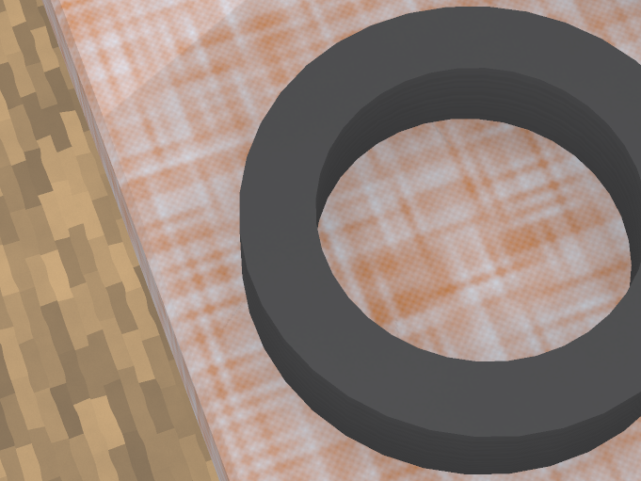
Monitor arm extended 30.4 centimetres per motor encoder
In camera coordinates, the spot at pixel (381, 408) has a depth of 40.9 centimetres.
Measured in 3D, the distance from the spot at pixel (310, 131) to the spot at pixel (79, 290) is 78.4 centimetres.
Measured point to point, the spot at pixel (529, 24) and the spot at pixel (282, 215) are 7.9 centimetres apart.
